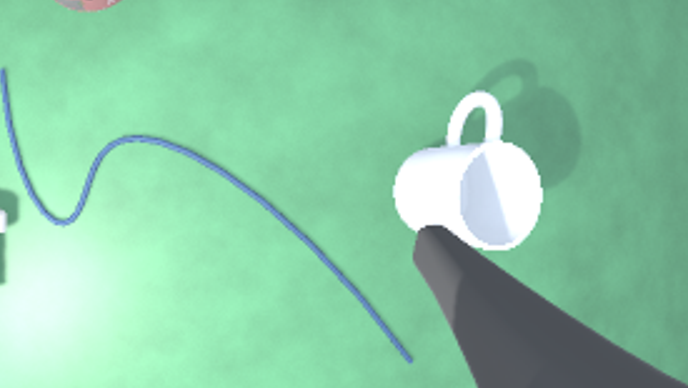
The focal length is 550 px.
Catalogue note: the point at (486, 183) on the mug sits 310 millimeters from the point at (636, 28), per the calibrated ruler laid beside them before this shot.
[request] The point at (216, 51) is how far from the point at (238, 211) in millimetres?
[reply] About 135 millimeters.
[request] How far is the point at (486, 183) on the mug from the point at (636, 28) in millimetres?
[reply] 310 millimeters.
